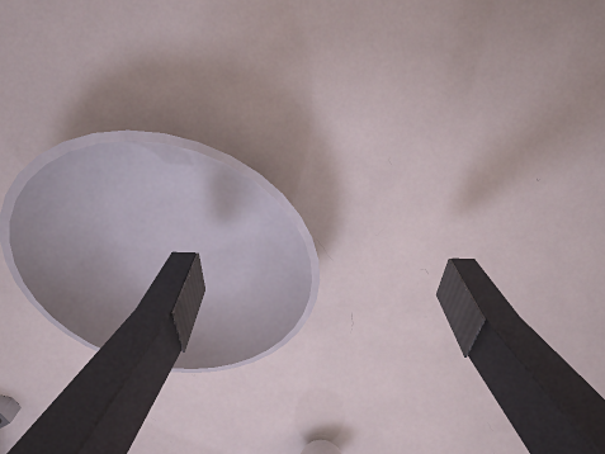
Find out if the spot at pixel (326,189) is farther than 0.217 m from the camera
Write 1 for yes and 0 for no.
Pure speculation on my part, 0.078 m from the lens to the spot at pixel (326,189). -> 0.
